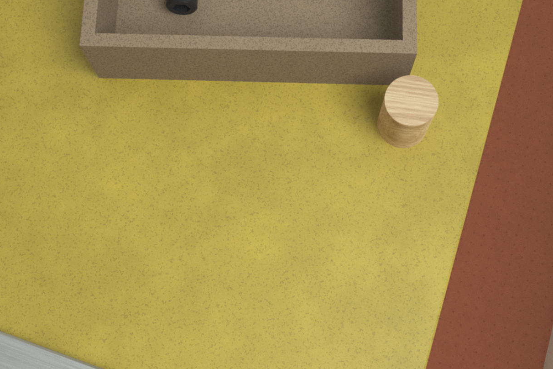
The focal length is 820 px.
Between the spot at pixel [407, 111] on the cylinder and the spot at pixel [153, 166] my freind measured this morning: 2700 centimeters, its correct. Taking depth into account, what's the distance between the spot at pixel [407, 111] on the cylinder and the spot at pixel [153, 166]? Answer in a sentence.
I think there's been a mix-up: it looks like 24.3 centimeters, not 2700 centimeters.
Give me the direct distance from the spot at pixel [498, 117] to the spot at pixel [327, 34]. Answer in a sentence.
My estimate is 105.5 centimeters.
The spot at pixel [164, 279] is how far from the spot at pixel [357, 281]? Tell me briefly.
17.6 centimeters or so.
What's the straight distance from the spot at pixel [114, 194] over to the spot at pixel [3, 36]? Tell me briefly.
20.3 centimeters
